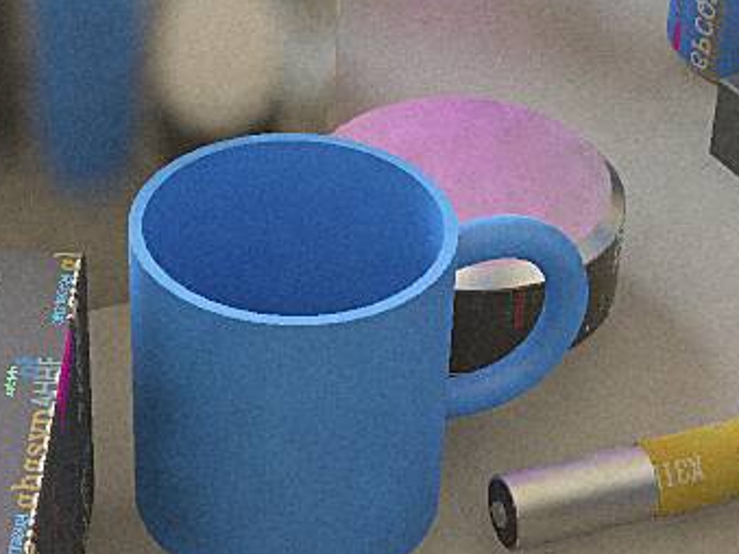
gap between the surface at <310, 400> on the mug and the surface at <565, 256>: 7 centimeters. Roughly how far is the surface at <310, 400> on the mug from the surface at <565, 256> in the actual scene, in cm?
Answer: 7
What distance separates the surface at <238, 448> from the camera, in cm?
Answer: 49
